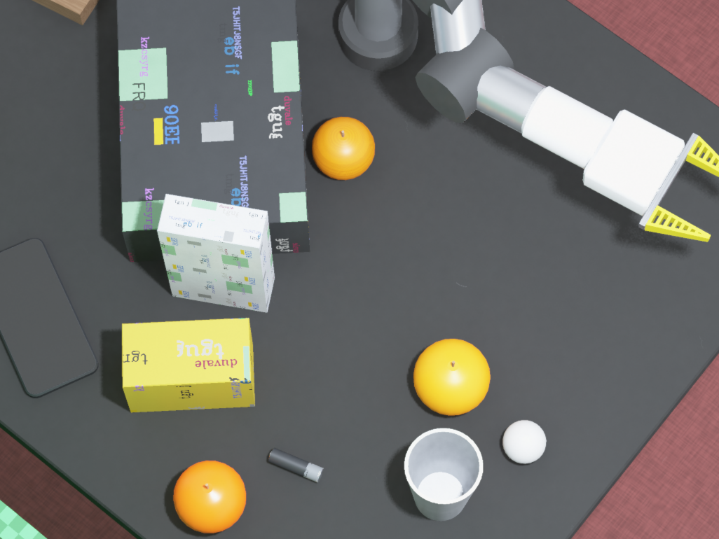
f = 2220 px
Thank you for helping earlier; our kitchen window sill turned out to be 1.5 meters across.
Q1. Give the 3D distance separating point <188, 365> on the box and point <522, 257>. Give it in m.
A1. 0.35 meters.

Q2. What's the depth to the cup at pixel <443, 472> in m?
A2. 2.04 meters.

